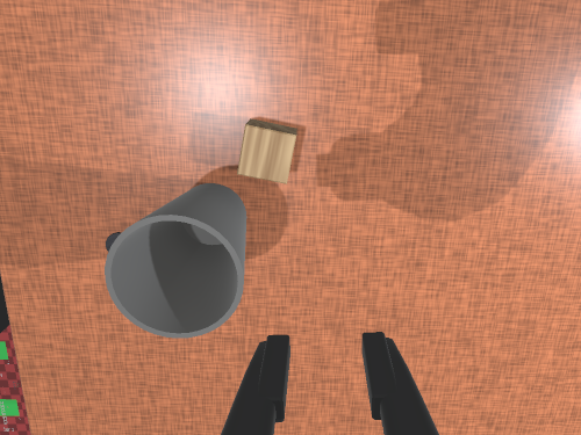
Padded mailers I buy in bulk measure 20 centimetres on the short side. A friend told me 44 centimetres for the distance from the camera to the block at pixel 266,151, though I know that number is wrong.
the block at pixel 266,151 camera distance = 27 centimetres
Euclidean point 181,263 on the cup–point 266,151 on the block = 9 centimetres
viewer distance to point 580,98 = 28 centimetres
